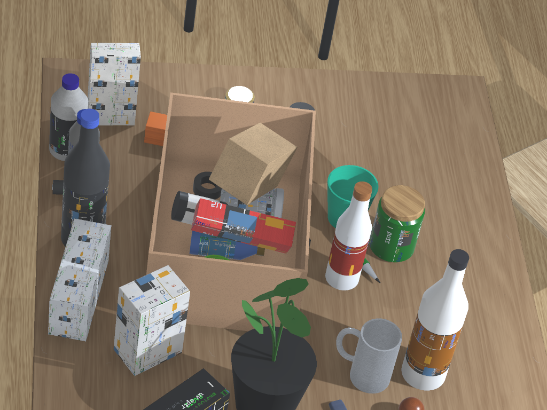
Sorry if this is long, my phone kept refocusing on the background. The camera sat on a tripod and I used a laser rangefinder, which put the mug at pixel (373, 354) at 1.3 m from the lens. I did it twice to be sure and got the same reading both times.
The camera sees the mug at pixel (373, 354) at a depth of 1.3 m.
